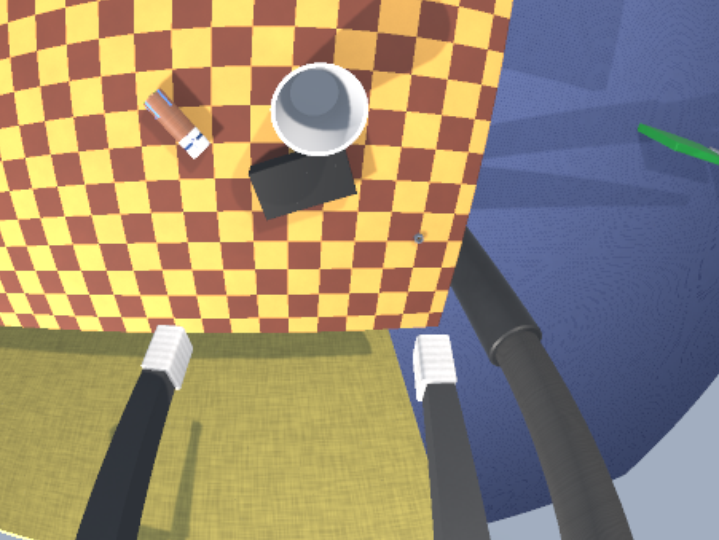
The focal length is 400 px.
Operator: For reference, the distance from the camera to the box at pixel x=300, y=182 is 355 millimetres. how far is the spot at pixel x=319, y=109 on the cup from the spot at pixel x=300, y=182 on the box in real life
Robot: Approximately 69 millimetres
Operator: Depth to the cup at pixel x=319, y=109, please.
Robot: Approximately 335 millimetres
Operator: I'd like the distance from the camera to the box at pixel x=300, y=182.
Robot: 355 millimetres
